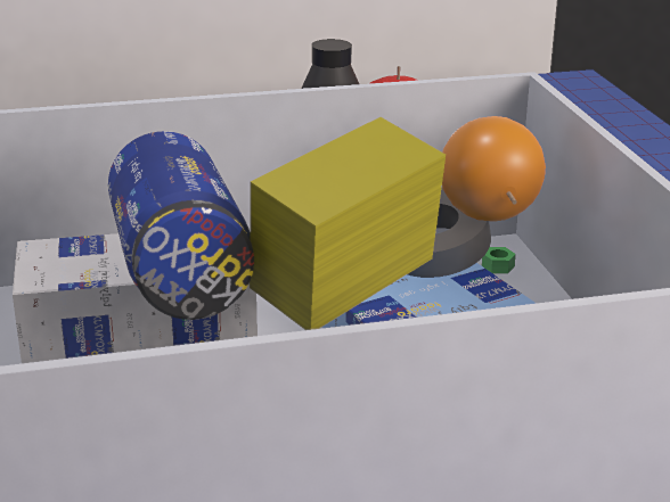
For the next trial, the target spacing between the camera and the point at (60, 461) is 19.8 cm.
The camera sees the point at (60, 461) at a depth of 47.7 cm.
